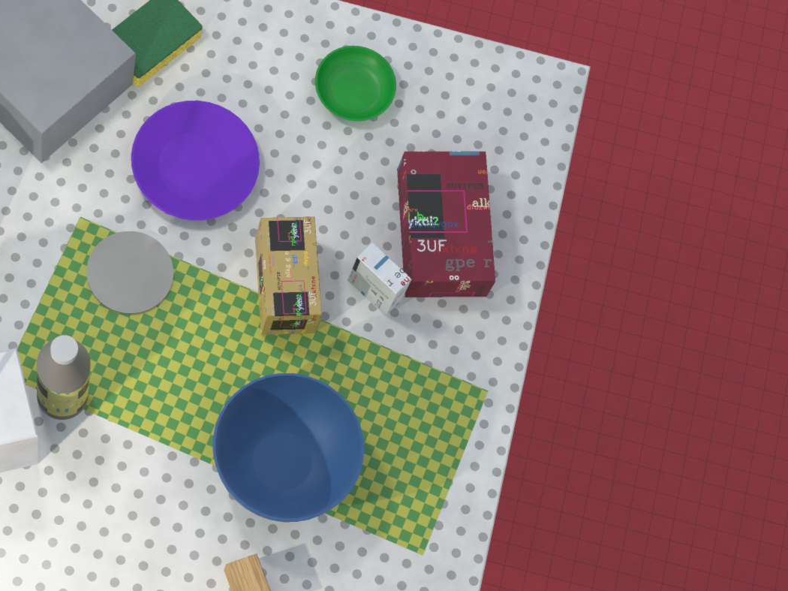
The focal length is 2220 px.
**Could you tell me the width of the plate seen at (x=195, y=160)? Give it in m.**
0.16m

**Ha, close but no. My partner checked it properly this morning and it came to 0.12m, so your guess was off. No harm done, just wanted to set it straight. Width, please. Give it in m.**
0.12m

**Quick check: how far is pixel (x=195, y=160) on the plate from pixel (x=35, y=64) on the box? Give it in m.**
0.18m

